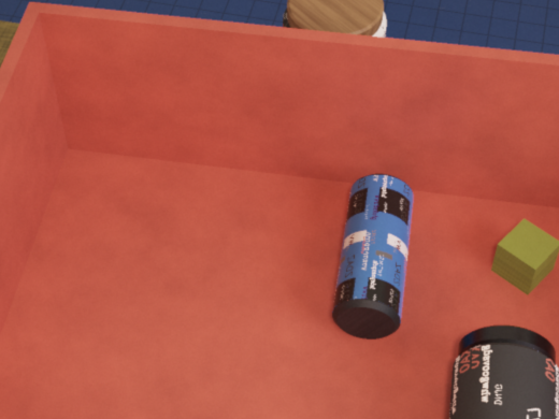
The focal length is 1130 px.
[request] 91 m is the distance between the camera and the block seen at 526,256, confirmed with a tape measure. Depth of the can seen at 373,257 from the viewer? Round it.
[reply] ~89 centimeters
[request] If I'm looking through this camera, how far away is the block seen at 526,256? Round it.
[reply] That 91 m doesn't fit this picture. I'd estimate 91 centimeters.
